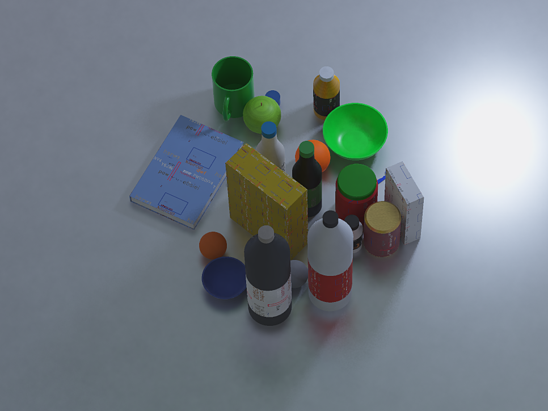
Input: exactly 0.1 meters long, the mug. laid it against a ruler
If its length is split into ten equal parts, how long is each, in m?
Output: 0.01 meters.
